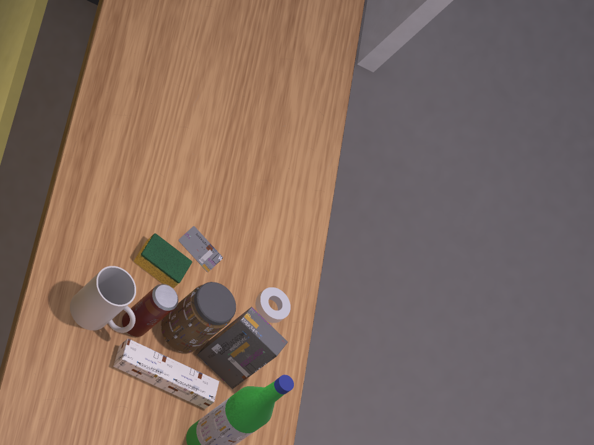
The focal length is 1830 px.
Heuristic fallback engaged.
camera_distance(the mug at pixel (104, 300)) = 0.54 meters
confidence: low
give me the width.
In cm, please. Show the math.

Depth ≈ 333.7 cm
Endpoints: (72, 298), (132, 299)
Span in pixels = √((132 − 72)² + (299 − 298)²) = 60 px
Actual span = depth × span in pixels ÷ focal length = 333.7 × 60 ÷ 1830 = 10.9 cm
